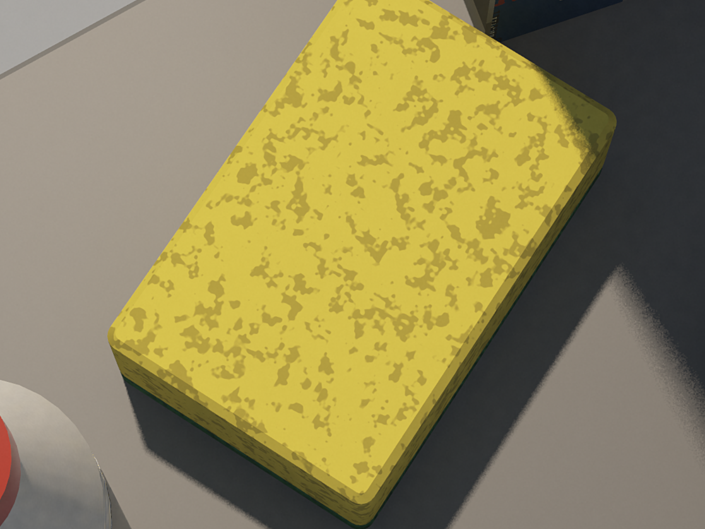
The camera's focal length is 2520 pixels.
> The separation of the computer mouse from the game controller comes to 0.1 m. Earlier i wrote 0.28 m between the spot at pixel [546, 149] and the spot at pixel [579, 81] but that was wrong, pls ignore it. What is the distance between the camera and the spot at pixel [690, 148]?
0.624 m.
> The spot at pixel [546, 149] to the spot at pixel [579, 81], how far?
0.051 m.
